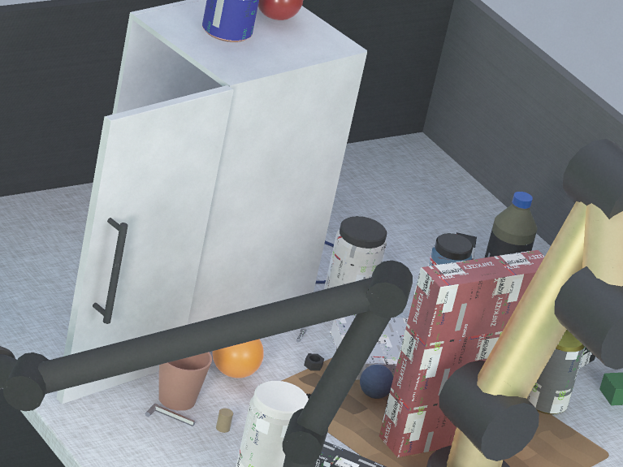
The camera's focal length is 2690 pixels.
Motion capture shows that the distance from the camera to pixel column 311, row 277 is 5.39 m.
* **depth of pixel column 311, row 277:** 5.39 m
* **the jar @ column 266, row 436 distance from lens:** 4.84 m
